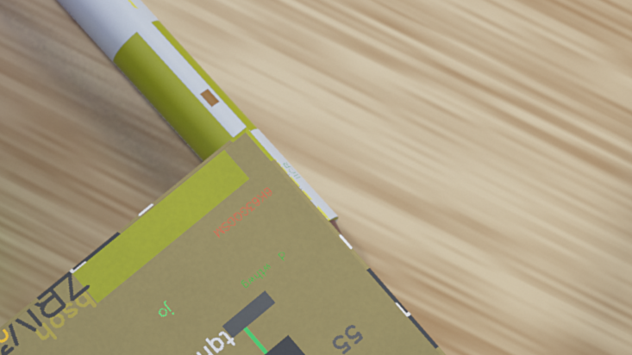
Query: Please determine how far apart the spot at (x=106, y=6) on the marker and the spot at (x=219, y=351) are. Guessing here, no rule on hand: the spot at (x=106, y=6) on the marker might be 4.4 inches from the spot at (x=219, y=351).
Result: My estimate is 5.9 inches.
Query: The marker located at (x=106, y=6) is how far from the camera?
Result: Approximately 23.3 inches.
